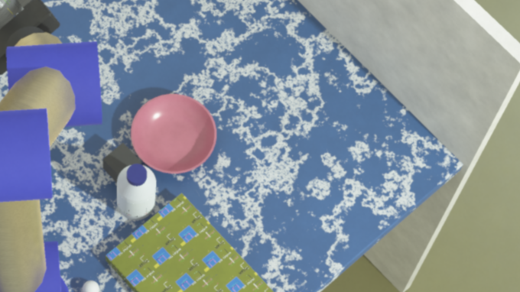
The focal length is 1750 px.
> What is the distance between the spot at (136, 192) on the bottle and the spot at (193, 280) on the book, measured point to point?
About 0.16 m apart.
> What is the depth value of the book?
The book sits about 2.56 m away.
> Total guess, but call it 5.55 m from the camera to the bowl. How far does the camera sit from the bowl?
Estimated at 2.67 m.
